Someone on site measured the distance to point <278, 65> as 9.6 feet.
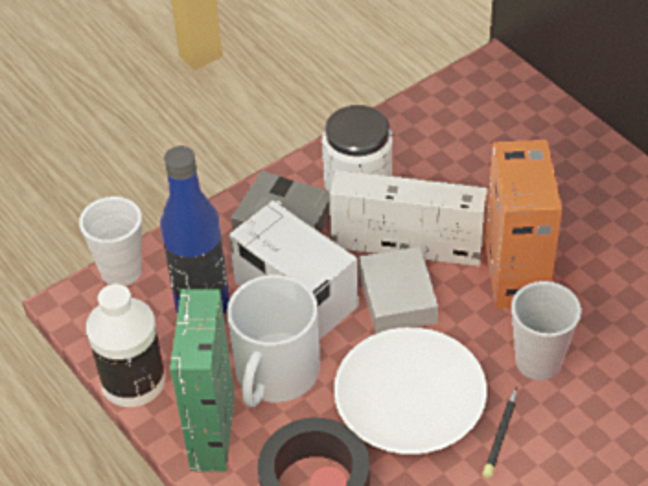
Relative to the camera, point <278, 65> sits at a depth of 9.6 feet.
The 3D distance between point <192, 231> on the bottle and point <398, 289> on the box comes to 0.8 feet.
